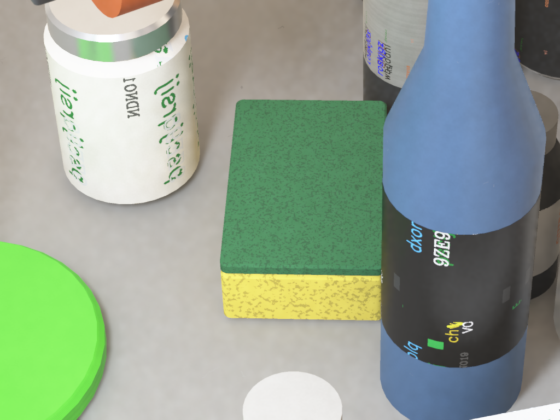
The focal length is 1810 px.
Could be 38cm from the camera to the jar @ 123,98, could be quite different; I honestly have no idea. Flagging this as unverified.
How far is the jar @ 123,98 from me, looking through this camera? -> 79.2cm.
